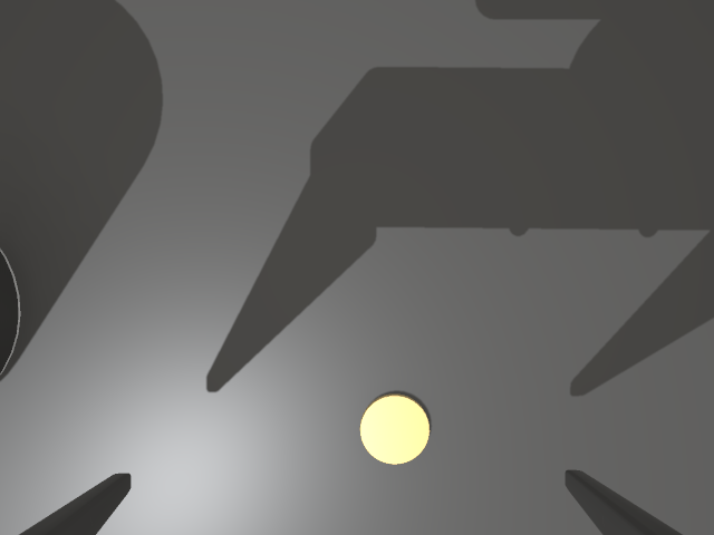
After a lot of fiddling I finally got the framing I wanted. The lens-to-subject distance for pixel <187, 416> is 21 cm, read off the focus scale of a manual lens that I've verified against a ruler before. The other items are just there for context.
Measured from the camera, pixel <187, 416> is 21 cm away.
